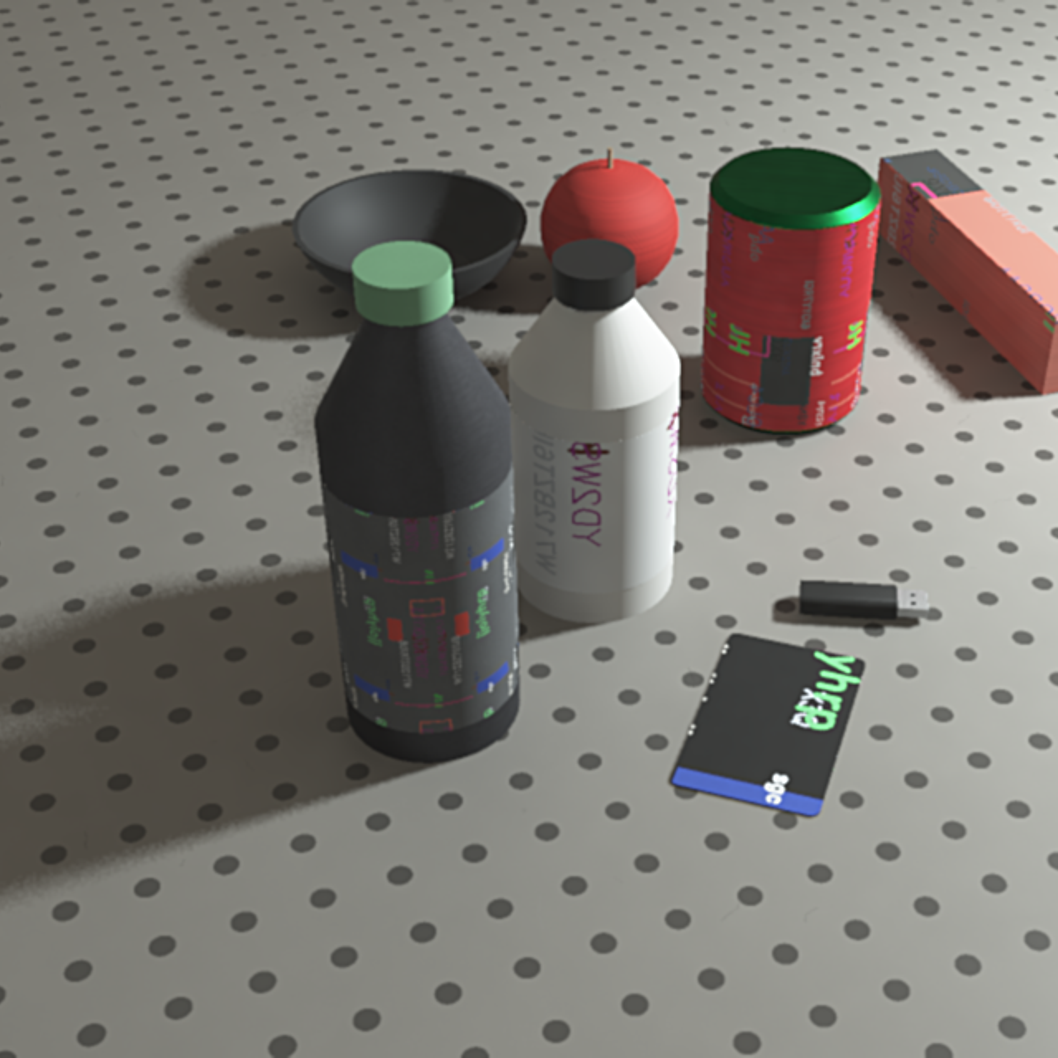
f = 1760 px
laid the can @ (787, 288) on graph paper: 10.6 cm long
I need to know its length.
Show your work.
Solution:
Real size ≈ 10.6 cm (as stated)
No estimate is needed, so the answer is 10.6 cm.
